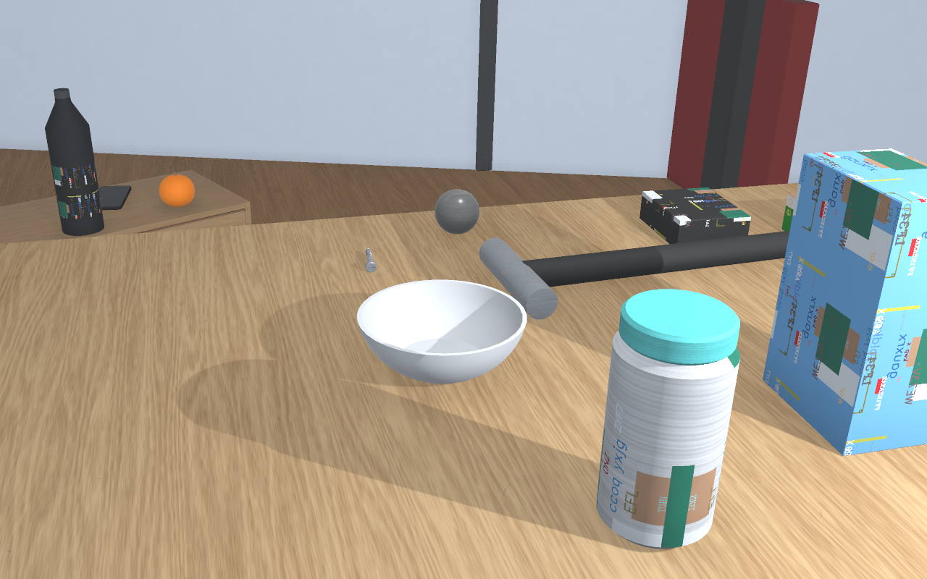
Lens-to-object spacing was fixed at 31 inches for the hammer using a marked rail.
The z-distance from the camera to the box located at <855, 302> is 21 inches.
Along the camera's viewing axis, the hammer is 31 inches out.
